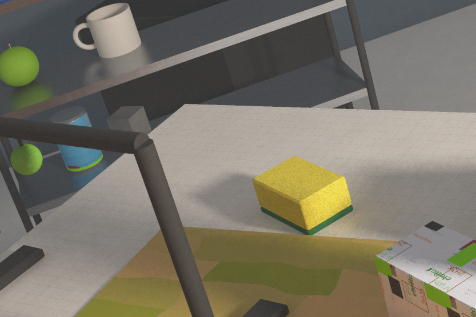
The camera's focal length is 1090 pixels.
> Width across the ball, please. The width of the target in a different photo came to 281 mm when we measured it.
Width-wise, the ball comes in at 26 mm.
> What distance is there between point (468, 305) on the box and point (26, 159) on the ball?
A string stretched from point (468, 305) on the box to point (26, 159) on the ball would measure 385 mm.
